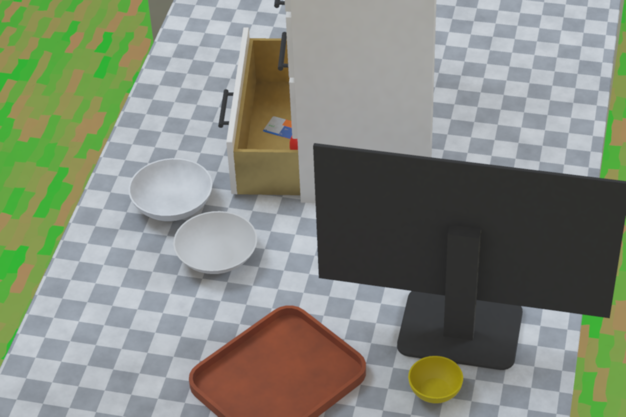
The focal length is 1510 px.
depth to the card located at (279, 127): 3.26 m
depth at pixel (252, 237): 3 m
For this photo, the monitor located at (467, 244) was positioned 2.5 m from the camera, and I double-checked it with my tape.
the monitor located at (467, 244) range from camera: 2.5 m
